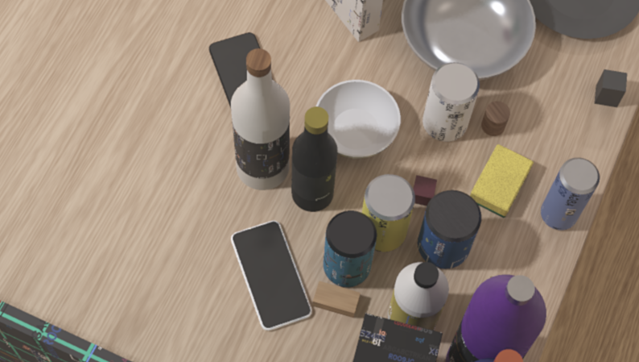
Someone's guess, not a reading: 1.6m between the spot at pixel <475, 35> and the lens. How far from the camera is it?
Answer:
1.8m
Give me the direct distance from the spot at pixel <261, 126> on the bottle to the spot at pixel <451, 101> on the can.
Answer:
0.3m
